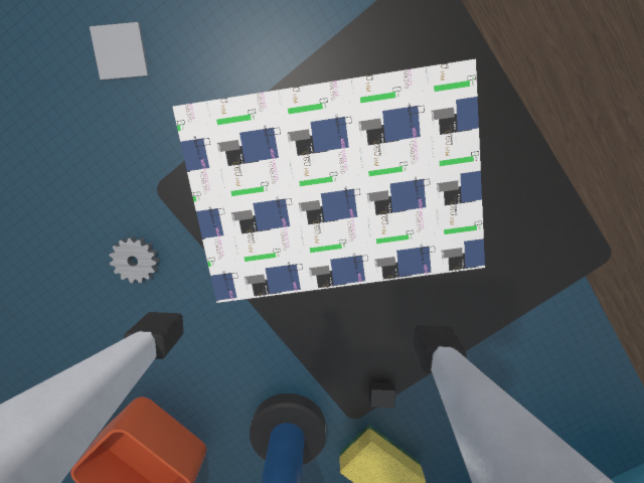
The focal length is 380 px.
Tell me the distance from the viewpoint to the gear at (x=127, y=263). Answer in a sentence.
Along the camera's viewing axis, the gear at (x=127, y=263) is 408 millimeters out.
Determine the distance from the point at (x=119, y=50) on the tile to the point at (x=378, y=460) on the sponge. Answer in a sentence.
Between the point at (x=119, y=50) on the tile and the point at (x=378, y=460) on the sponge, the distance is 509 millimeters.
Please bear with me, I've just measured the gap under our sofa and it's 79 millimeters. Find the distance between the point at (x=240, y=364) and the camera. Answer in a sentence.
Measured from the camera, the point at (x=240, y=364) is 447 millimeters away.
